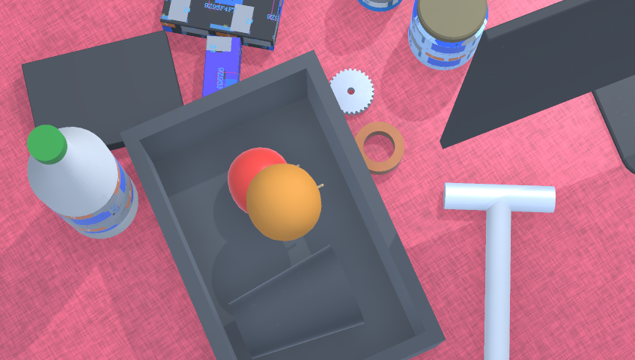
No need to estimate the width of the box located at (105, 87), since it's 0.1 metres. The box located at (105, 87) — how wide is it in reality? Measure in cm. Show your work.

Actual span ≈ 10.0 cm (your figure)
No estimate is needed, so the answer is 10.0 cm.
